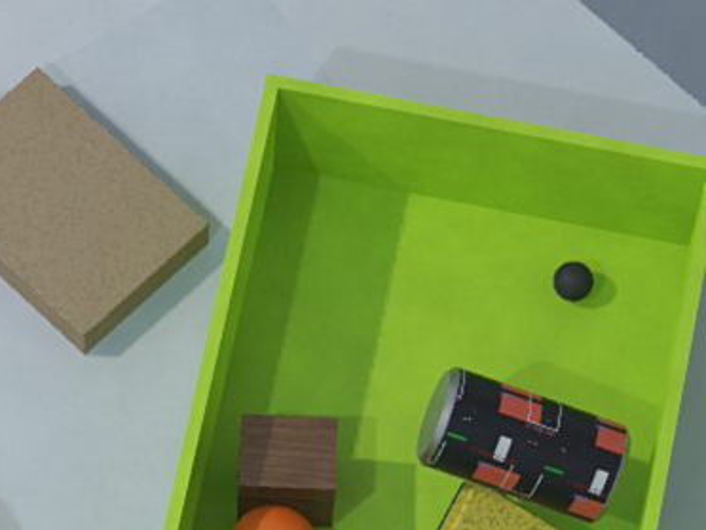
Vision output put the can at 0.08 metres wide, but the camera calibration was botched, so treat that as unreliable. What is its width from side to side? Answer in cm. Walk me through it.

Distance from the camera ≈ 287.2 cm
Opposite edges: (506, 494), (541, 396)
Apparent span = √((541 - 506)² + (494 - 396)²) = 104 px
Focal length ≈ 4580 px
Actual span = distance from the camera · apparent span / focal length = 287.2 · 104 / 4580 = 6.5 cm
